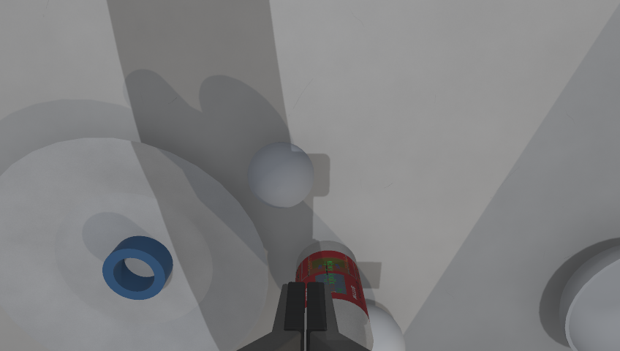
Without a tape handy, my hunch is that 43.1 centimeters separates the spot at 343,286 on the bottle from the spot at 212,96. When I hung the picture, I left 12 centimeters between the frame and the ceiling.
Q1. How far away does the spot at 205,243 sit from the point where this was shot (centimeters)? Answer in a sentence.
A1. Measured from the camera, the spot at 205,243 is 30.4 cm away.

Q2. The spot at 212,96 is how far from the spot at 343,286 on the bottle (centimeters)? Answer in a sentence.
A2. A straight line from the spot at 343,286 on the bottle to the spot at 212,96 would be 16.3 cm long.

